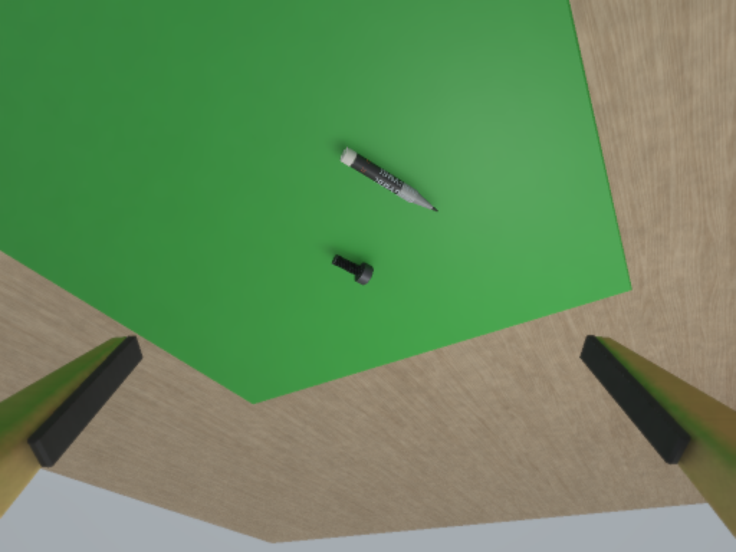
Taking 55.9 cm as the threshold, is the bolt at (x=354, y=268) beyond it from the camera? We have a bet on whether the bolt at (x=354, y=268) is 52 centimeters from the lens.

No.

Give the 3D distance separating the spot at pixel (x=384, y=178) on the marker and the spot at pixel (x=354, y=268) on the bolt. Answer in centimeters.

I get 10.7 cm.

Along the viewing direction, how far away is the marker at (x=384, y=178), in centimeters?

The camera is 31.9 cm from the marker at (x=384, y=178).

